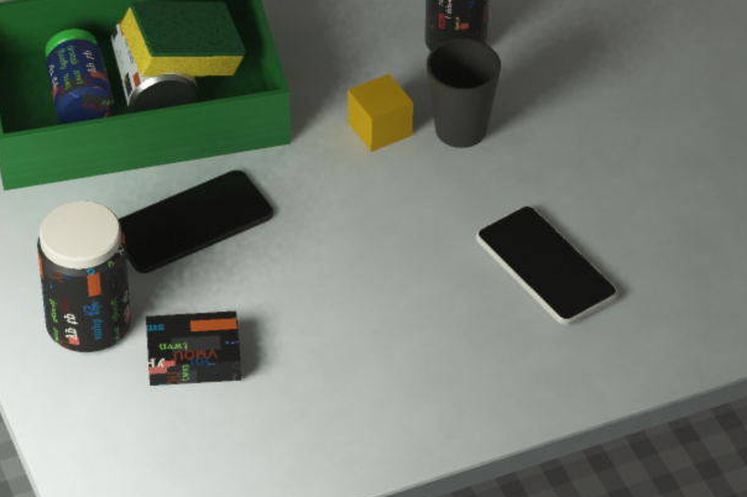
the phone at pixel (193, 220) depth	3.01 m
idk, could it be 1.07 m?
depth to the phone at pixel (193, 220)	3.01 m
